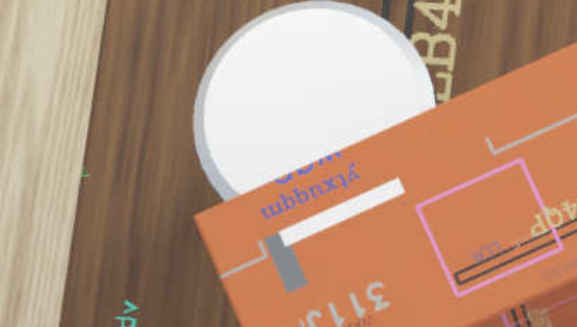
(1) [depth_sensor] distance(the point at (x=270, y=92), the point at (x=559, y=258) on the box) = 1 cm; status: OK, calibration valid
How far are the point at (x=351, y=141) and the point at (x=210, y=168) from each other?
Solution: Approximately 4.4 cm.
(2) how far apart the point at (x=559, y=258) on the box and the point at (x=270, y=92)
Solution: It looks closer to 16.3 cm, so I'd double-check that 1 cm.
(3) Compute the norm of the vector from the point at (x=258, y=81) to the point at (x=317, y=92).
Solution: Approximately 1.9 cm.
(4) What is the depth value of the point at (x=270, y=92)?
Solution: Approximately 111.7 cm.
